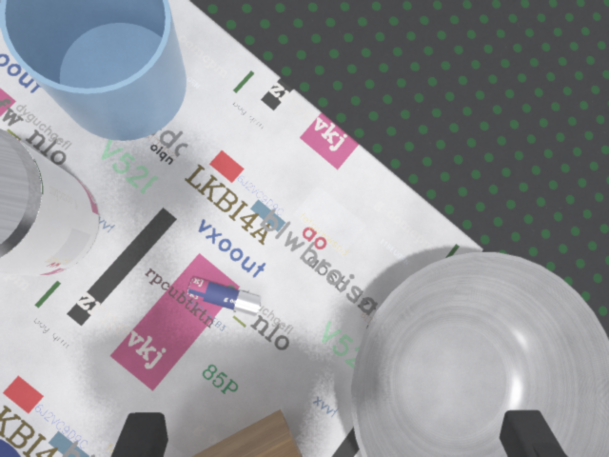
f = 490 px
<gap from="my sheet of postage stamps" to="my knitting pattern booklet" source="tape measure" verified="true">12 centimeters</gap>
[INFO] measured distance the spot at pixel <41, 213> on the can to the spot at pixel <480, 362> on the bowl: 31 centimeters
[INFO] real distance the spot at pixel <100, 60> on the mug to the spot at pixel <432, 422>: 36 centimeters
